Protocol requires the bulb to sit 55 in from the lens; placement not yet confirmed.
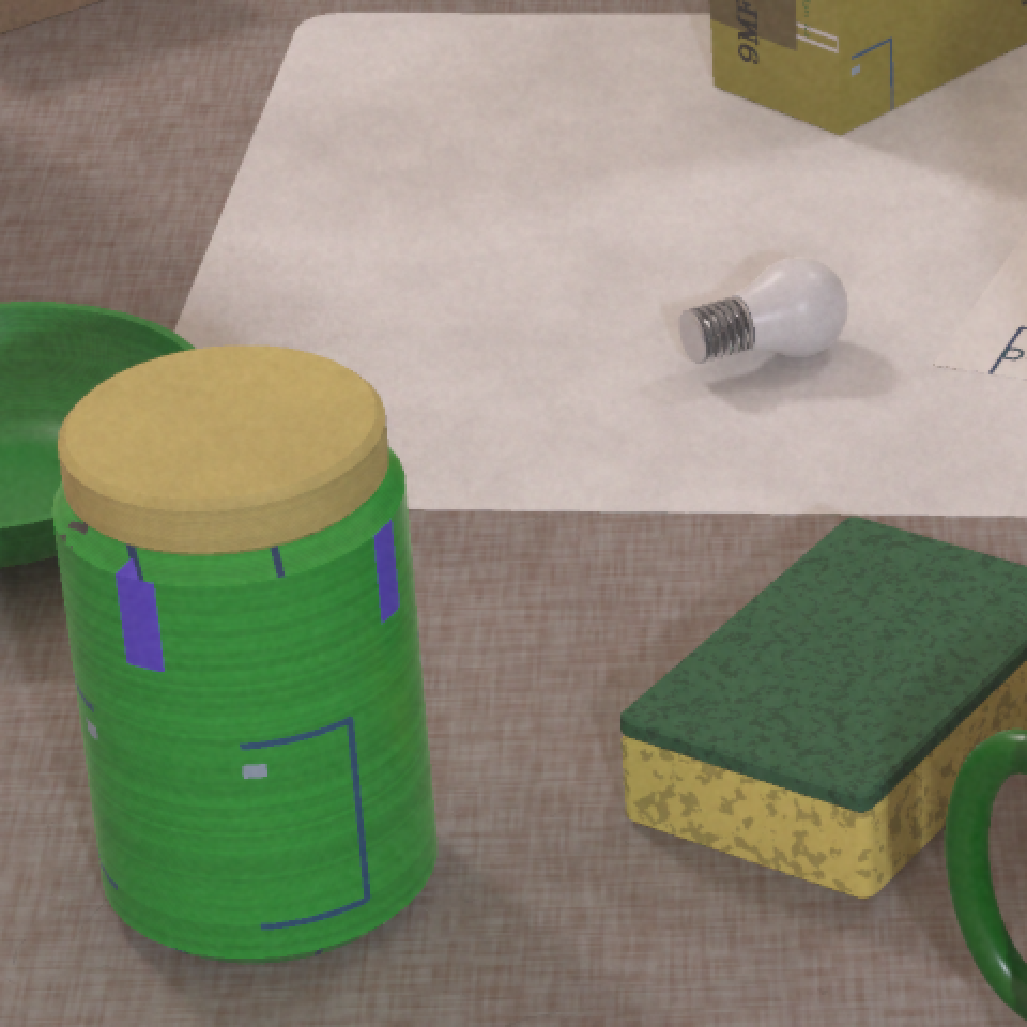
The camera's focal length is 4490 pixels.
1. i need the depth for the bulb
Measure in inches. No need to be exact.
52 in.
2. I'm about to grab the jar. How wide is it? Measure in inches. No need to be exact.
3 in.
